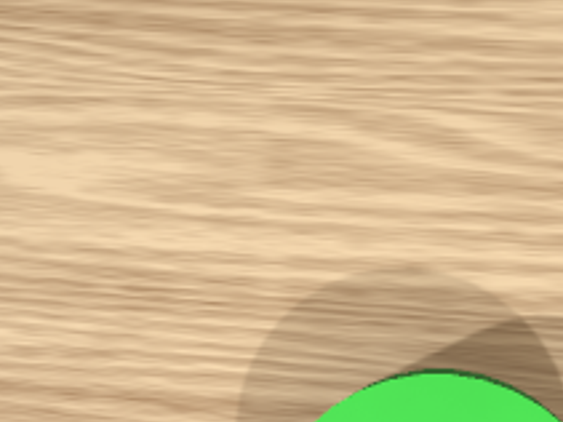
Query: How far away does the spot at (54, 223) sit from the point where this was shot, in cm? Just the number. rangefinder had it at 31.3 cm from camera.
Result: 31.3
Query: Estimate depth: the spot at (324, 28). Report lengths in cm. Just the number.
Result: 29.5
